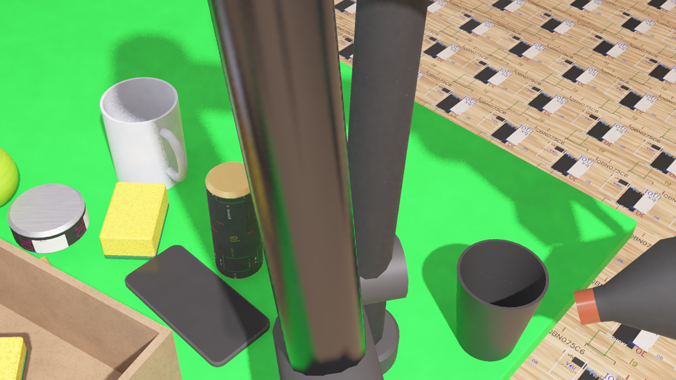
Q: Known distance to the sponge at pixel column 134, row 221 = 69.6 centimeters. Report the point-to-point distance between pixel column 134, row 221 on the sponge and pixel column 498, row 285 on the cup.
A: about 31.7 centimeters
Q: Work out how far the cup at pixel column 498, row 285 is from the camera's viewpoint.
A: about 64.6 centimeters
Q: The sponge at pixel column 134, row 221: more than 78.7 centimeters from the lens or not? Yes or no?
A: no
